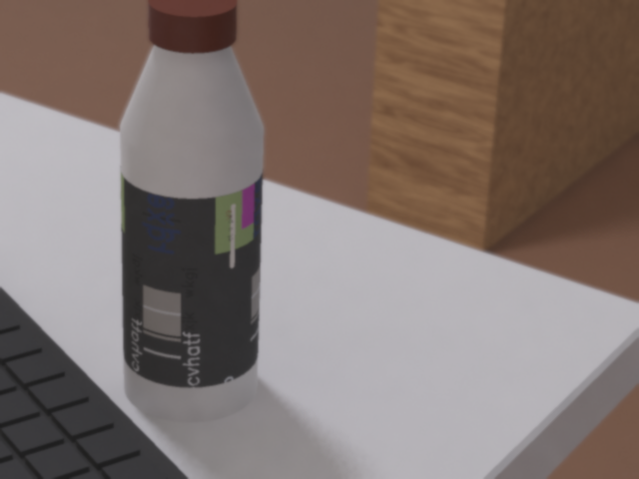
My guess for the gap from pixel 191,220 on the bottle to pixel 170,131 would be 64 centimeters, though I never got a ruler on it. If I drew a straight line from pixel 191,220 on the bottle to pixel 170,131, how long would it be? 3.2 centimeters
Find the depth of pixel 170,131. 60.3 centimeters
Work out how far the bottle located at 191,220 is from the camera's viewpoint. 61.4 centimeters
